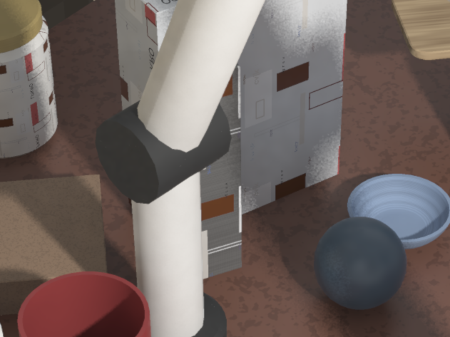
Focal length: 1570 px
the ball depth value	1.1 meters
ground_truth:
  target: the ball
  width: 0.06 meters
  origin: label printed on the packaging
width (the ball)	0.06 meters
